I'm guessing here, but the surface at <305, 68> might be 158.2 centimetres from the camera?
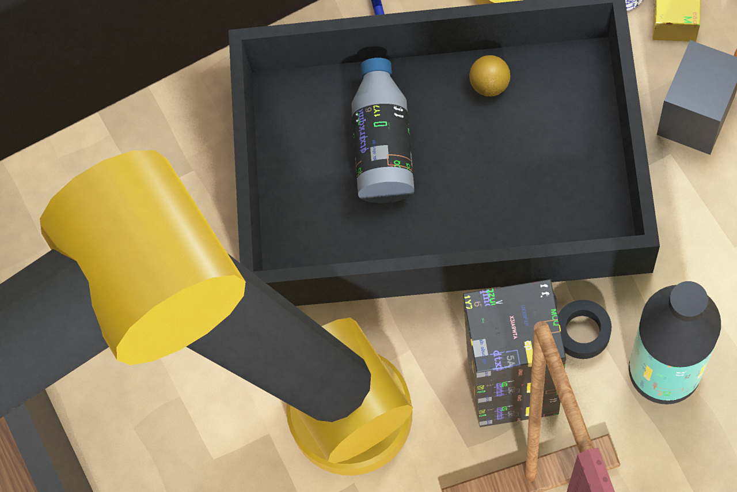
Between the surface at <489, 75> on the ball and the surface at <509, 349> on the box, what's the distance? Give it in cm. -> Roughly 35.1 centimetres in a straight line.
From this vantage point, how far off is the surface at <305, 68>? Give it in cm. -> Looks like 165.8 centimetres.
